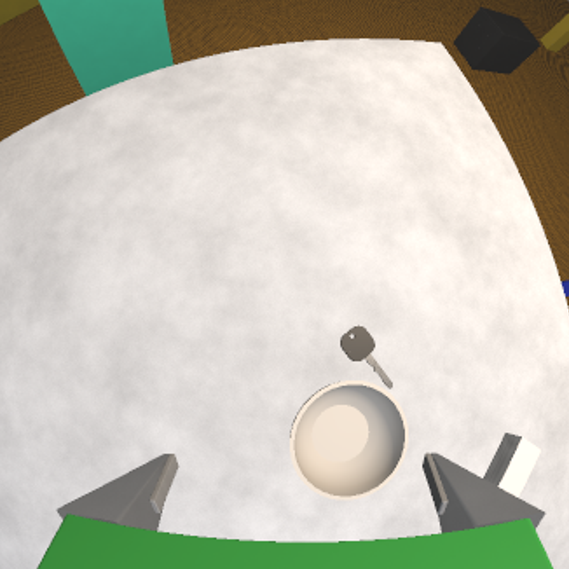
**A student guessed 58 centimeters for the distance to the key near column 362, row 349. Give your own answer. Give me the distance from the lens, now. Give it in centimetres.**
roughly 25.8 cm

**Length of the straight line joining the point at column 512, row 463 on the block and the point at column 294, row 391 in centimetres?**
roughly 20.6 cm

